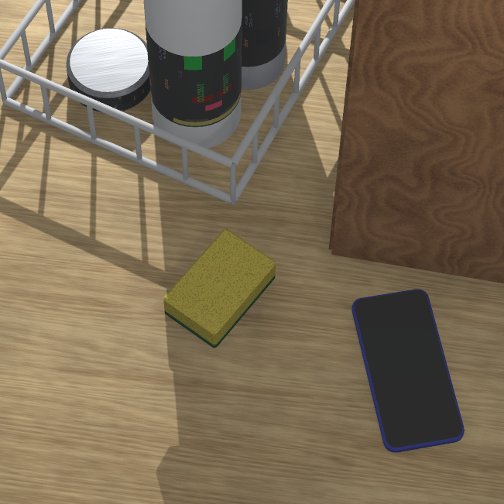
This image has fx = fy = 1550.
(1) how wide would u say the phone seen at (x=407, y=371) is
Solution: The phone seen at (x=407, y=371): about 0.07 metres.
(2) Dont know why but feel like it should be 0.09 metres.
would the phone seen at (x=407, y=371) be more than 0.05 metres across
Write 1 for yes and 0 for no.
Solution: 1
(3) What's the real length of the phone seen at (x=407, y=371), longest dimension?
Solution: It's about 0.15 metres long.
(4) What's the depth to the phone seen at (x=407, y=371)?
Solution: I'd say 1.38 metres.
